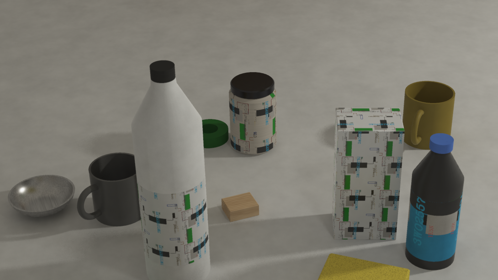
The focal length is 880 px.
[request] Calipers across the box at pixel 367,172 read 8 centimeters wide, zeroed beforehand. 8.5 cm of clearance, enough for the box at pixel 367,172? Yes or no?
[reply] Yes.
